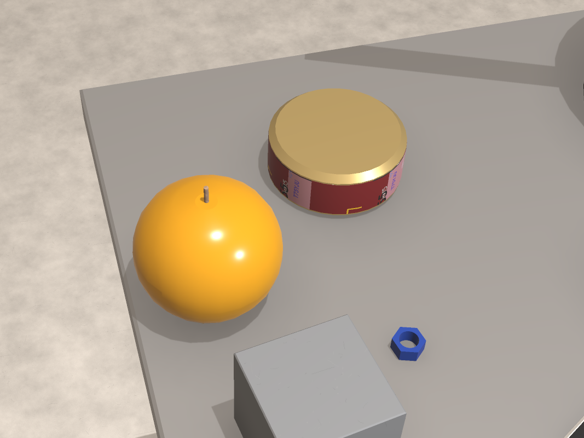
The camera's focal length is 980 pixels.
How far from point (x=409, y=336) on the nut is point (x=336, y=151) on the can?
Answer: Approximately 12.2 centimetres.
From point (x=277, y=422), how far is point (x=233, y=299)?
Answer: Close to 8.6 centimetres.
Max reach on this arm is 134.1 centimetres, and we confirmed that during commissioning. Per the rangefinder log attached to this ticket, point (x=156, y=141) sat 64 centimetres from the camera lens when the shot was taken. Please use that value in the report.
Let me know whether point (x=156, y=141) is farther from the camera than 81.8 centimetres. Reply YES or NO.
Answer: NO.
